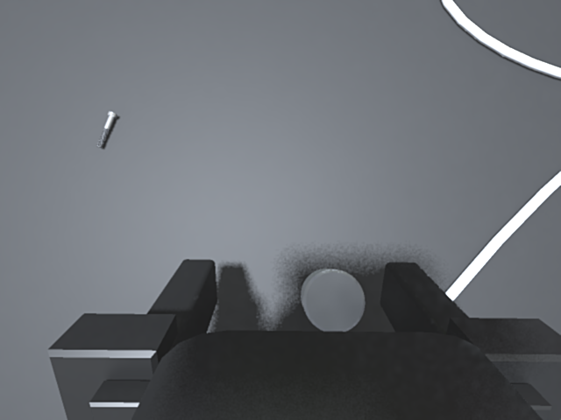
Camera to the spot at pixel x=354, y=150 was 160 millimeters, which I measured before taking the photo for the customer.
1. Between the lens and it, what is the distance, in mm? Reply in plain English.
I'll go with the given 160 millimeters.
